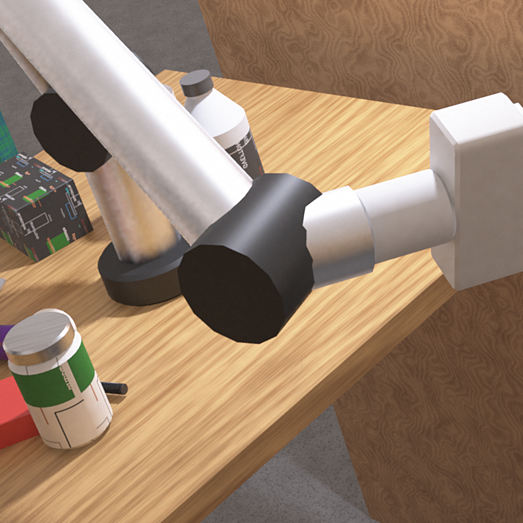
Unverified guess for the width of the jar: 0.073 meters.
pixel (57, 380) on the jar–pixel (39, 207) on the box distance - 0.36 meters
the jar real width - 0.061 meters
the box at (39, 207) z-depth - 1.492 meters
